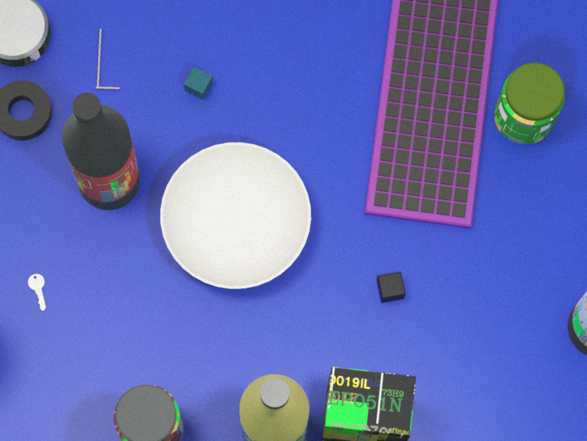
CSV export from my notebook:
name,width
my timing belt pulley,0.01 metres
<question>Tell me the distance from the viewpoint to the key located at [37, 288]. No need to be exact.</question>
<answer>~2.3 metres</answer>
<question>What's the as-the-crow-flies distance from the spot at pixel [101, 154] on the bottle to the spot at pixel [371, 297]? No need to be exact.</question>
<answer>~0.4 metres</answer>
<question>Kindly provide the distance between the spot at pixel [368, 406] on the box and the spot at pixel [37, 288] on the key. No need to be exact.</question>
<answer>~0.5 metres</answer>
